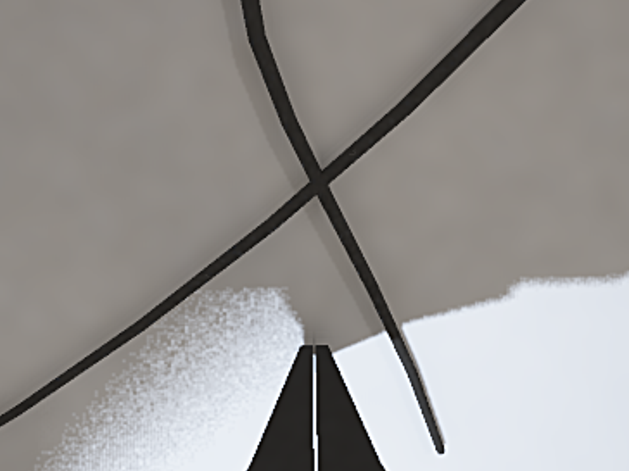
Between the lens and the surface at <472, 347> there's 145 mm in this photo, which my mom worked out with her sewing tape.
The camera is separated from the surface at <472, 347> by 145 mm.
